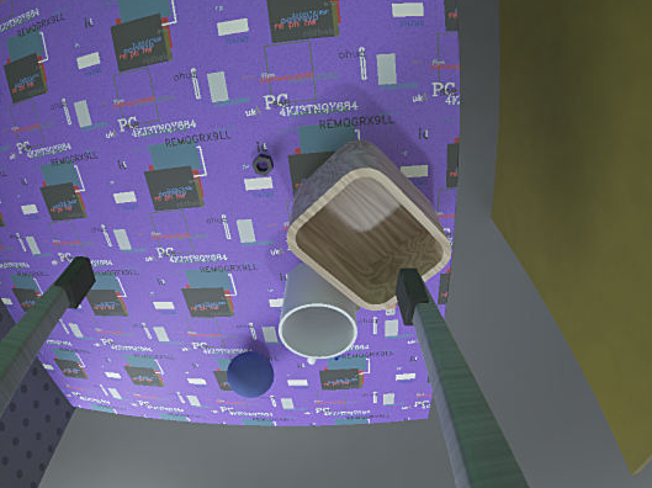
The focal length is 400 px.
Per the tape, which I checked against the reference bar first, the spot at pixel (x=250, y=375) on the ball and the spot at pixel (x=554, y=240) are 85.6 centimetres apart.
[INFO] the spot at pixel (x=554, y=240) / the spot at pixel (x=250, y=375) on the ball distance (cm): 85.6
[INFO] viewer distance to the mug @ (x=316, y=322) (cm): 59.9
